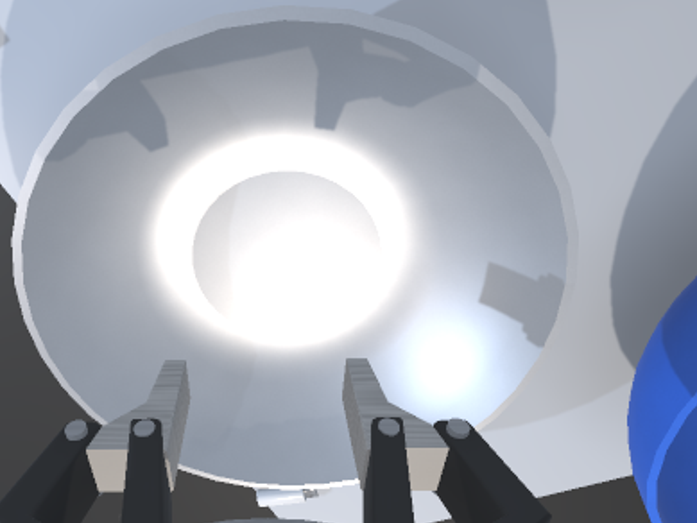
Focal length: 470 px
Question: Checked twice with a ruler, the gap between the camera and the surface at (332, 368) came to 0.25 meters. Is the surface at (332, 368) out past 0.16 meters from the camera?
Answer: Yes

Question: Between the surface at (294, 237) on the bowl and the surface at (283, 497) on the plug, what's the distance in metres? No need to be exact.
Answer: ~0.19 meters

